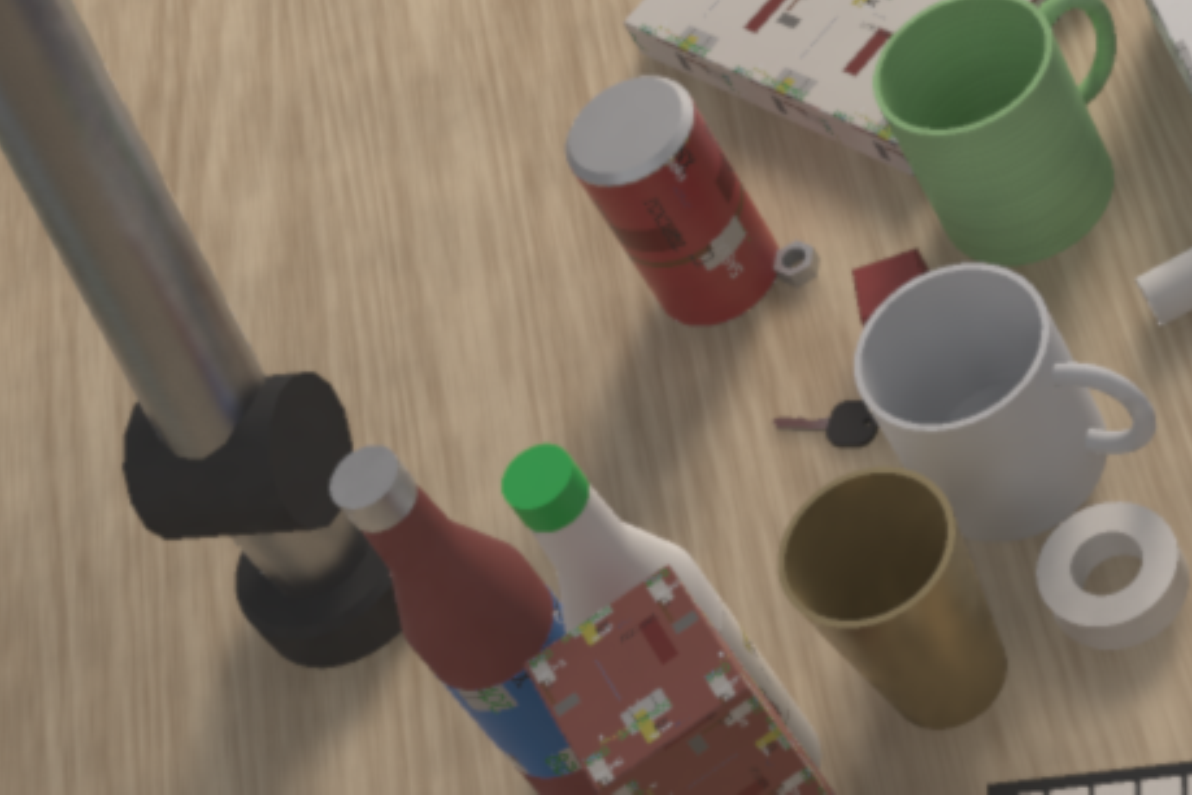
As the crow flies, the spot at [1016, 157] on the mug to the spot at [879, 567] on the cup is 0.7 feet.
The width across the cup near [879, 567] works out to 0.2 feet.
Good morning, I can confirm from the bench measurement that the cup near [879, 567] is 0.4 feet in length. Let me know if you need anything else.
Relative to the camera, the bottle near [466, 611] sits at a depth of 4.2 feet.
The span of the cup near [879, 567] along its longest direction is 0.4 feet.
